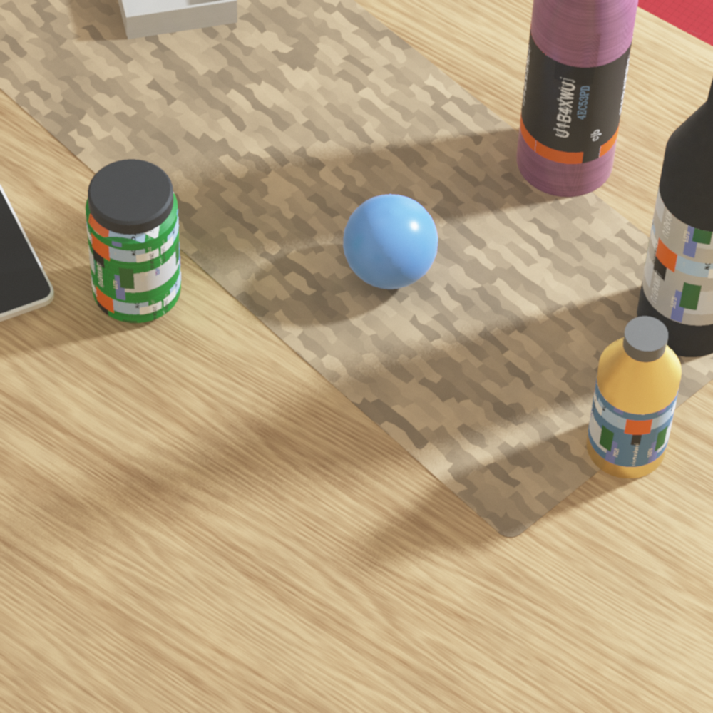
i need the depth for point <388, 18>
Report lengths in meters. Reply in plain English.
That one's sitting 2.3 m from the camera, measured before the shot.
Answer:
Seen from the camera, point <388, 18> lies at a depth of 2.3 m.
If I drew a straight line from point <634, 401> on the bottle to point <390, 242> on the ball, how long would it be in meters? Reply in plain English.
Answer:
The direct distance between point <634, 401> on the bottle and point <390, 242> on the ball works out to 0.24 m.
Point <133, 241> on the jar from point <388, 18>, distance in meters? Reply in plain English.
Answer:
Measured in 3D, the distance from point <133, 241> on the jar to point <388, 18> is 0.39 m.
